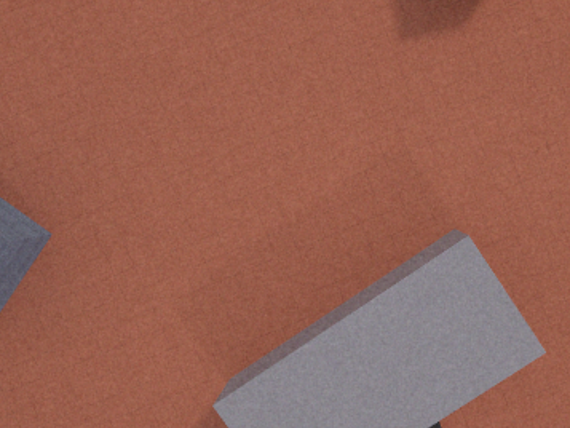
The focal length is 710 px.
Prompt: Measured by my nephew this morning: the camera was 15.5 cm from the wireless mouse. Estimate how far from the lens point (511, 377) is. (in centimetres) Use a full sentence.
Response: Along the camera's viewing axis, point (511, 377) is 28.2 cm out.

